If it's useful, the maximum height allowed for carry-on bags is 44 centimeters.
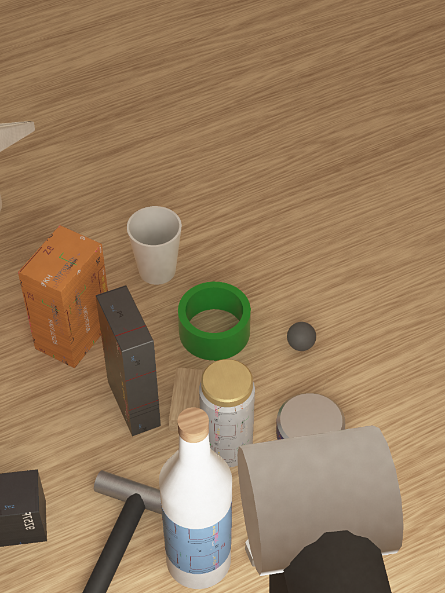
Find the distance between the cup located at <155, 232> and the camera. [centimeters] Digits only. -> 156.5
